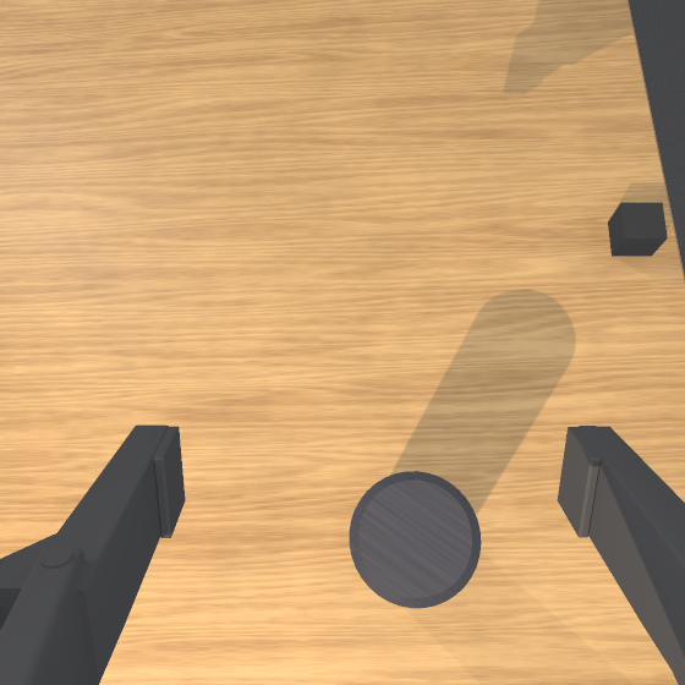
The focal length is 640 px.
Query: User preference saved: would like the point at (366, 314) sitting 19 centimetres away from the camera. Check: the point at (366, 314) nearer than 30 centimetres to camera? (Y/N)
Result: N.
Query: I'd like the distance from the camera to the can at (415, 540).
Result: 26 centimetres.
